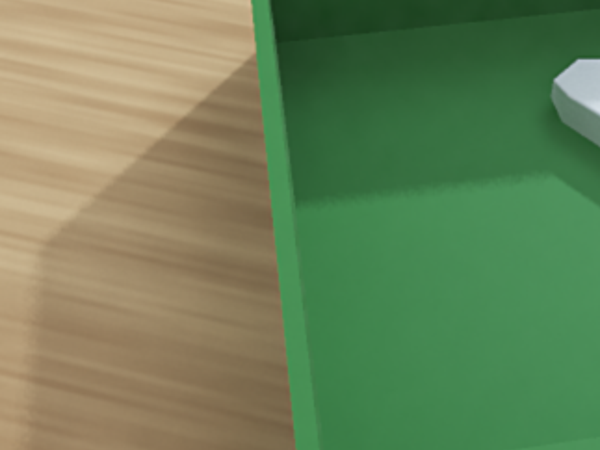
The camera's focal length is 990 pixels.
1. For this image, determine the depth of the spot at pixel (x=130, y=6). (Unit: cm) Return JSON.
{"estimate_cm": 26.5}
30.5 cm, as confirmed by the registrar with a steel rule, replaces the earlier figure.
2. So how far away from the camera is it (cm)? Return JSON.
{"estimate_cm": 30.5}
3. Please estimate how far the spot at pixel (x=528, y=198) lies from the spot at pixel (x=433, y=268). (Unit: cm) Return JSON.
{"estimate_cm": 3.3}
